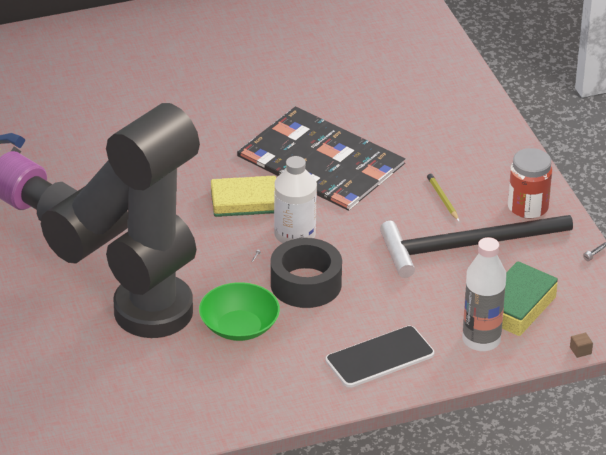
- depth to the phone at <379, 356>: 3.76 meters
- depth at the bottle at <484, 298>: 3.72 meters
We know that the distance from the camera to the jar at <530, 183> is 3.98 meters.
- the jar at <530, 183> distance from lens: 3.98 meters
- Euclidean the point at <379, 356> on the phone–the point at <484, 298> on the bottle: 0.18 meters
